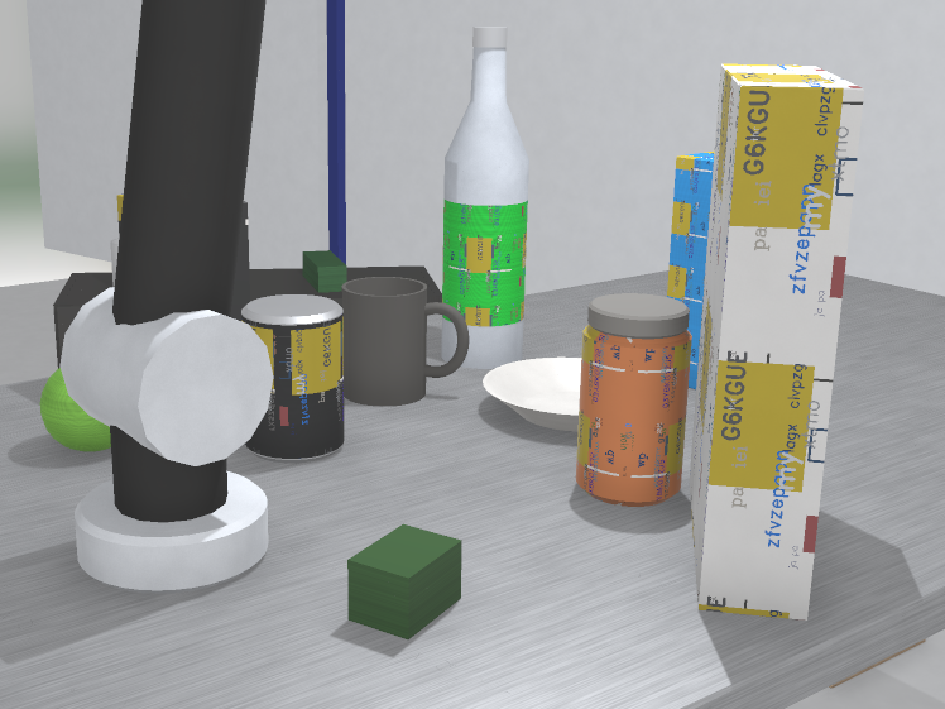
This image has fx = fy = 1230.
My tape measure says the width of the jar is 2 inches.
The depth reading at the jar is 23 inches.
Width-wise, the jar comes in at 2 inches.
